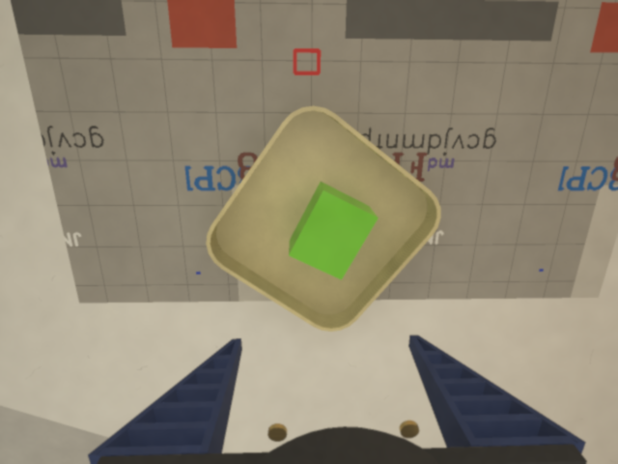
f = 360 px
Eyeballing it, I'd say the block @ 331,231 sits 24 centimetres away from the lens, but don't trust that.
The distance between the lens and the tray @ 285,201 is 27.2 centimetres.
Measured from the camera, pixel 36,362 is 31.5 centimetres away.
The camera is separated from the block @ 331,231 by 24.6 centimetres.
